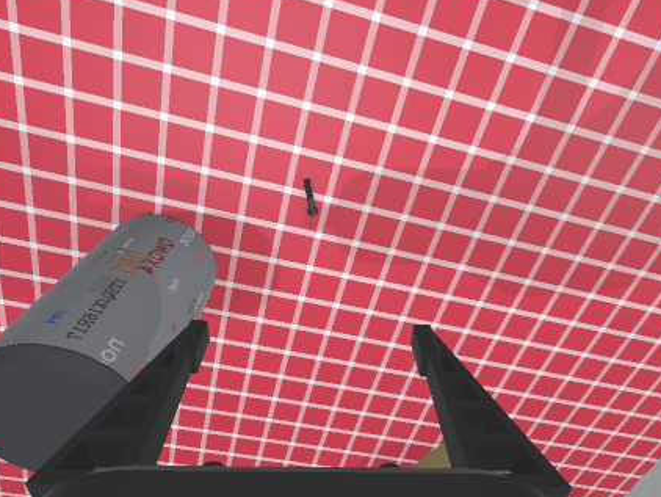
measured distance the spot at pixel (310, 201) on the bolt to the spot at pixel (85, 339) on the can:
13.1 cm
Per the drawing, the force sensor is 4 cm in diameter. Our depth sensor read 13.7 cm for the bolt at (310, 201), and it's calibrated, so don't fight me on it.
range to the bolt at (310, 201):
13.7 cm
